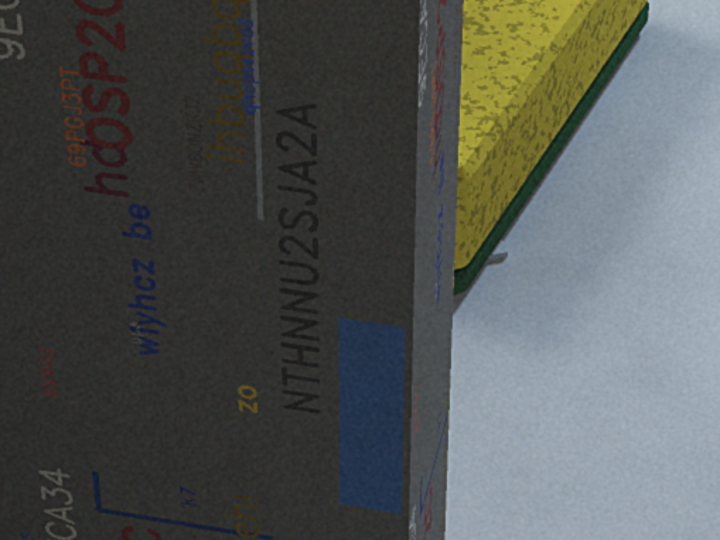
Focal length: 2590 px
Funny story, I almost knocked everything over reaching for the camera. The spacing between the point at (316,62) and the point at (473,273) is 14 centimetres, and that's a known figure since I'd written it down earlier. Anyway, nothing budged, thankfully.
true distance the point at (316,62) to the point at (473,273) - 14 centimetres.
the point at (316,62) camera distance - 29.9 centimetres.
